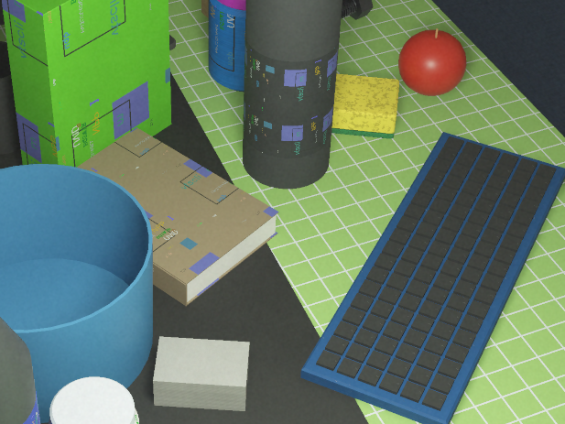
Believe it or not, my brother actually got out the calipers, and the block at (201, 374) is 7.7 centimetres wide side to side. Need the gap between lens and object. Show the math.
Actual span = 7.7 cm, as given
Opposite edges: (154, 370), (248, 376)
Span in the image = sqrt((248 - 154)**2 + (376 - 370)**2) = 94 px
Focal length ~ 1310 px
Distance = focal length * actual span / span in the image = 1310 * 7.7 / 94 = 107.3 cm
